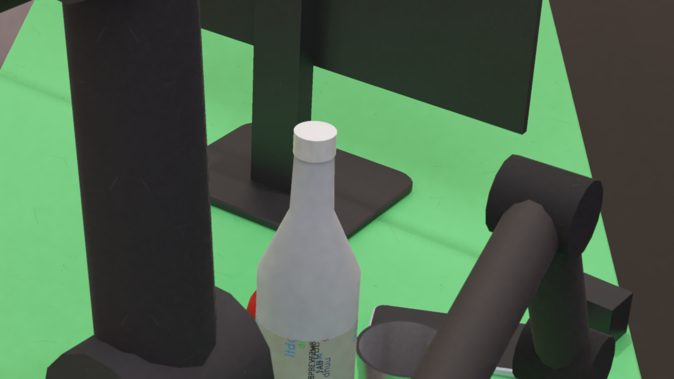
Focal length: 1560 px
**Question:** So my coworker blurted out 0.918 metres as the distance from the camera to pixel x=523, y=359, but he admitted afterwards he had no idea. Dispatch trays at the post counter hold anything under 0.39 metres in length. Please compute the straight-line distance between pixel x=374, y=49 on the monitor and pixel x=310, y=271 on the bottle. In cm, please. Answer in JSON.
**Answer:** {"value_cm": 43.1}

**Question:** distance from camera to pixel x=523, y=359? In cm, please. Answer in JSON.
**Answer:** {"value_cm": 113.9}

